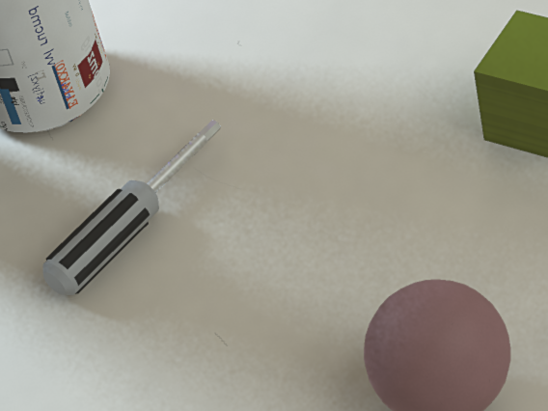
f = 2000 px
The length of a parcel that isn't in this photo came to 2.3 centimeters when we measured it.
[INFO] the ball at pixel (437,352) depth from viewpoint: 74.5 centimeters
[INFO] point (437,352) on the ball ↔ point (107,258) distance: 18.5 centimeters
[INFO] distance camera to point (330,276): 84.9 centimeters
